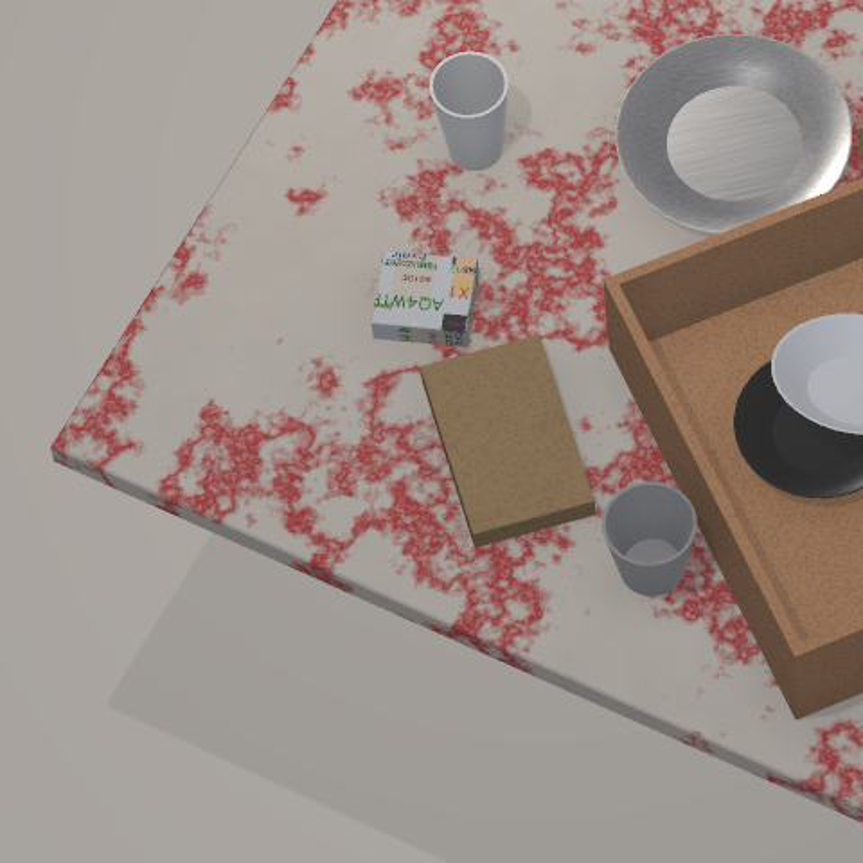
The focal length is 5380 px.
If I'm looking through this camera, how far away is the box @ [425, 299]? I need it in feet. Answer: Close to 15.5 feet.
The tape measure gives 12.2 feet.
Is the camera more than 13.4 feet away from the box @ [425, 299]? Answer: No
